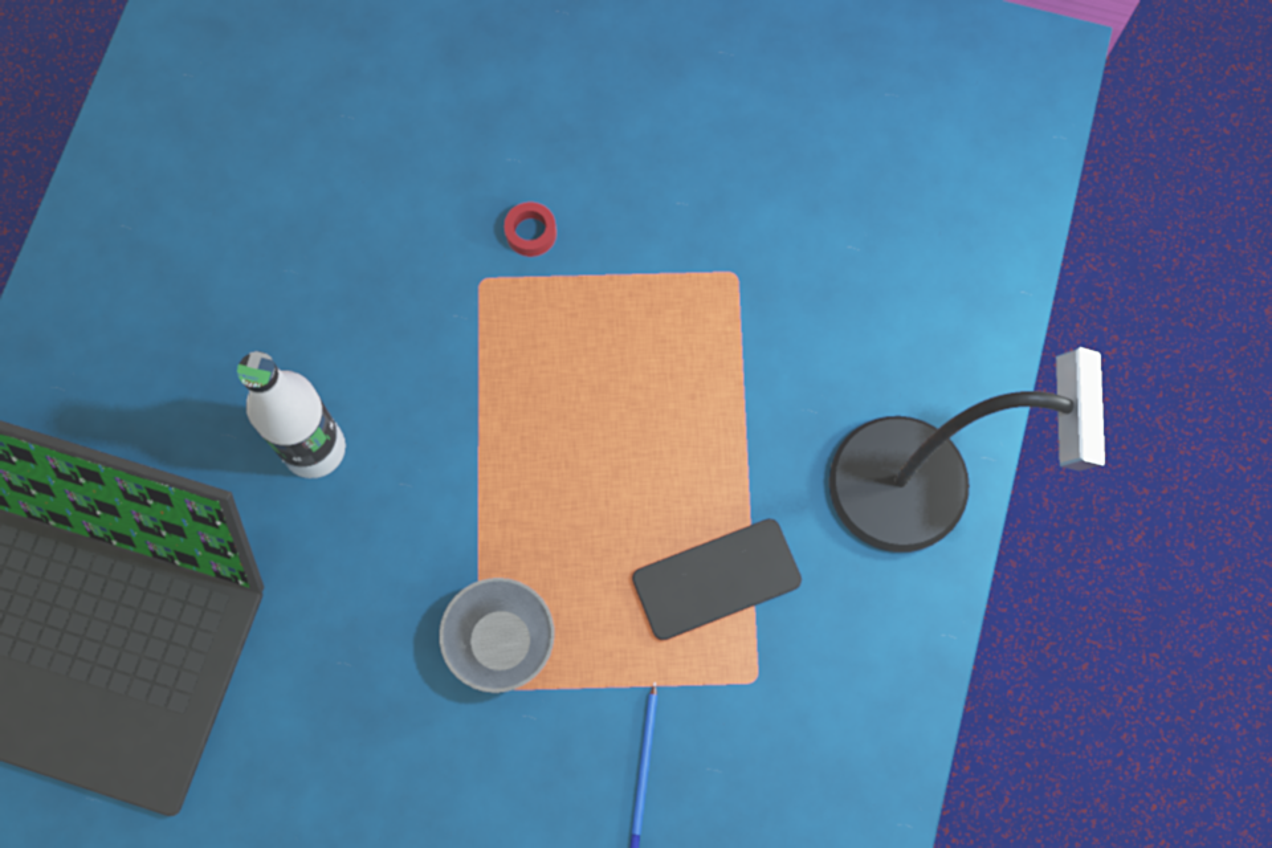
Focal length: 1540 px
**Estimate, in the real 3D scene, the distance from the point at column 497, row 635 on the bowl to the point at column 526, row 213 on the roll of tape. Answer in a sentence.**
It comes to 0.41 m.

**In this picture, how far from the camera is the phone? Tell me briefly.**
Maybe 1.41 m.

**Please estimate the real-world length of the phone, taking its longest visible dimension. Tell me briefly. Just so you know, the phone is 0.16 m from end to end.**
0.16 m.

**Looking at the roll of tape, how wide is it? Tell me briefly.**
0.05 m

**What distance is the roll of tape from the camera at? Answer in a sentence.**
It's 1.65 m away.

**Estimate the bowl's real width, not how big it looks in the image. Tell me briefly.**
0.11 m wide.

